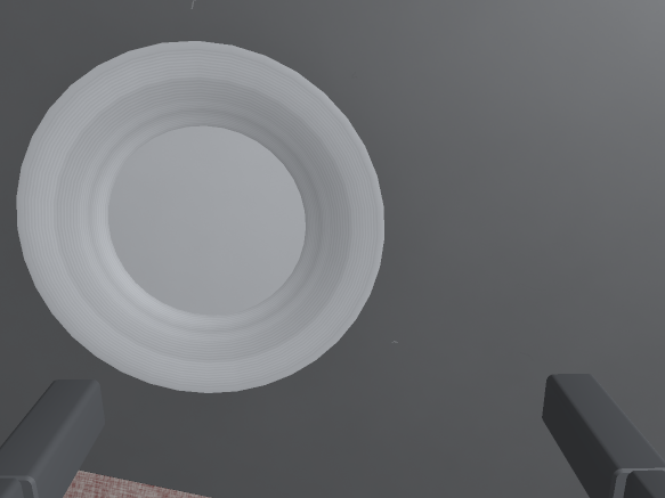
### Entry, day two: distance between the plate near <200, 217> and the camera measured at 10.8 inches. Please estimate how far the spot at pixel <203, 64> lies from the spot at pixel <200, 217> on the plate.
~2.7 inches.

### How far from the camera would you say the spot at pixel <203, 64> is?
~9.6 inches.

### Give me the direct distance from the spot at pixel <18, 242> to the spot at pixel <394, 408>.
~8.1 inches.

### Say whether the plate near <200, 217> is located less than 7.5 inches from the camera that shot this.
No.

